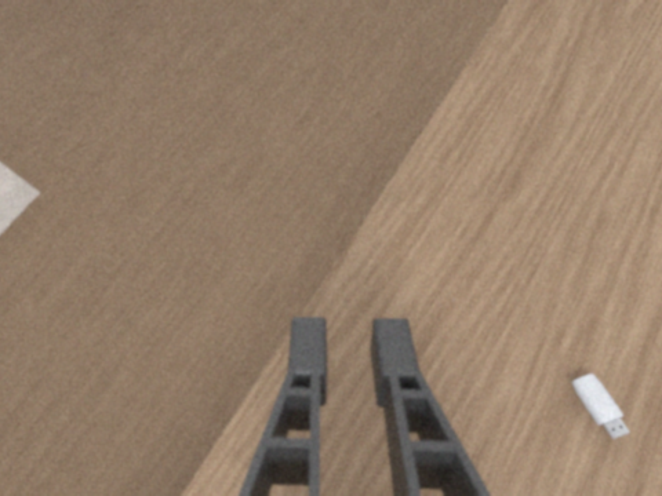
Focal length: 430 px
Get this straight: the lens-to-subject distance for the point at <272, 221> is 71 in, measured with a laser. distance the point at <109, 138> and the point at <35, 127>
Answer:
27.4 in
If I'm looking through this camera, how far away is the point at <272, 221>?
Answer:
71 in
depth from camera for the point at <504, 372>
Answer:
12.2 in
